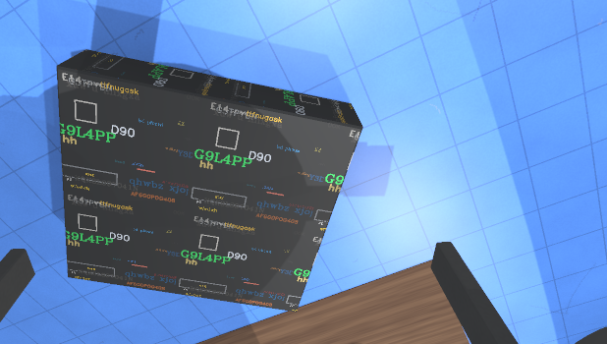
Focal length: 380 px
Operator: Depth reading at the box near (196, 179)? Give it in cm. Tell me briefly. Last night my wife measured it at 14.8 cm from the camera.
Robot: The answer is 14.8 centimeters.
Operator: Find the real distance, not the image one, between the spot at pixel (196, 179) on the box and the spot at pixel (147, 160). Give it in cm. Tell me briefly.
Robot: I get 2 centimeters.
